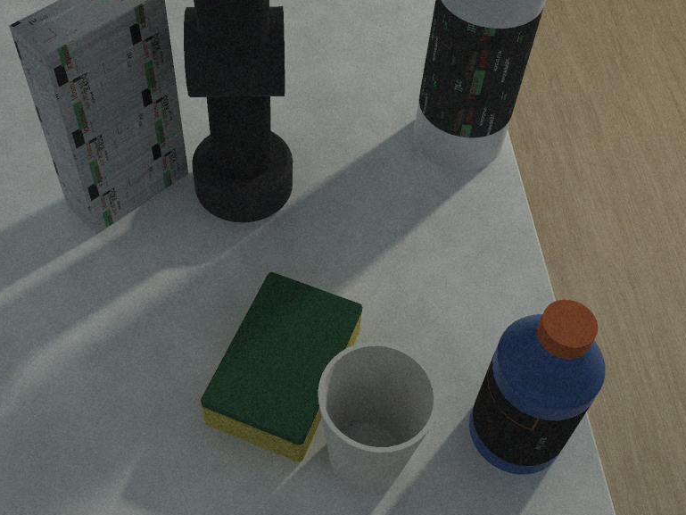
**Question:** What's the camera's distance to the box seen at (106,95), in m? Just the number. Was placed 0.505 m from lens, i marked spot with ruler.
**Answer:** 0.505

